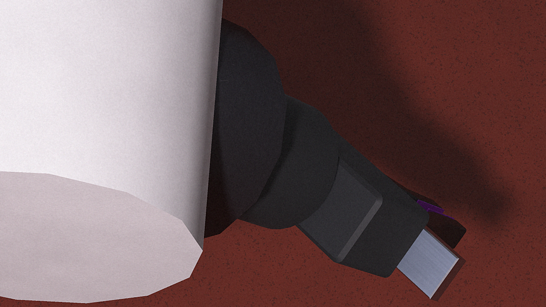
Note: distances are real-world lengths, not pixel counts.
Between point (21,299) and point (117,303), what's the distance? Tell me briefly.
344 mm or so.
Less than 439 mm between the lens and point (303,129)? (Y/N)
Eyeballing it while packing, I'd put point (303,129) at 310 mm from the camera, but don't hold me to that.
N
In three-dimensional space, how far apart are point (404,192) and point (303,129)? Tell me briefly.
56 mm or so.
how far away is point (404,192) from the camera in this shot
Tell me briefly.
Looks like 643 mm.
